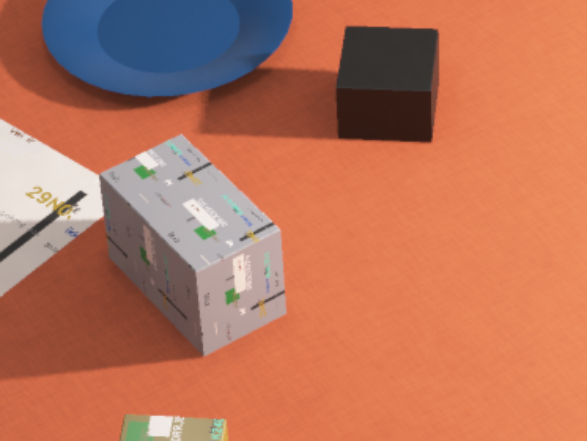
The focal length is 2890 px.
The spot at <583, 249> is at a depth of 208 centimeters.
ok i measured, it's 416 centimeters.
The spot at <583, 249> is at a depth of 416 centimeters.
